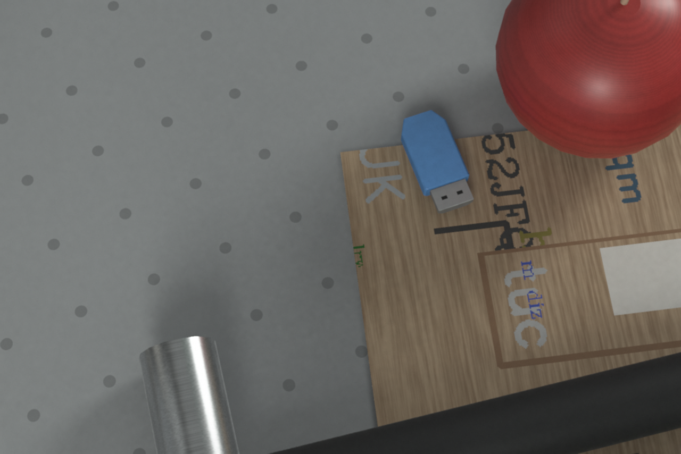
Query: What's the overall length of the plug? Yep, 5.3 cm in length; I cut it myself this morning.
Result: 5.3 cm
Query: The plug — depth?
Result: about 55.6 cm
